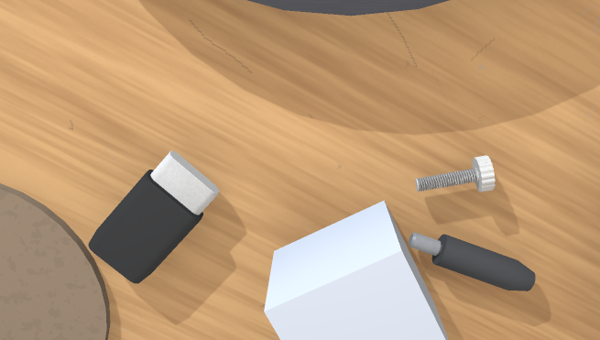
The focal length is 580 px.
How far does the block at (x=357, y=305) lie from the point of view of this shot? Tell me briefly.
Maybe 6.7 in.
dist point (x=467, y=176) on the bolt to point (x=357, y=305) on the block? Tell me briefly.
Straight line: 2.4 in.
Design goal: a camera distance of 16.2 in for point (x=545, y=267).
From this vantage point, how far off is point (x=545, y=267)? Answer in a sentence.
It's about 8.4 in away.
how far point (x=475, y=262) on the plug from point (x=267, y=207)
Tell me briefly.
Straight line: 3 in.
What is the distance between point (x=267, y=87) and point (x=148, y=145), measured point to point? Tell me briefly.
Somewhere around 1.8 in.
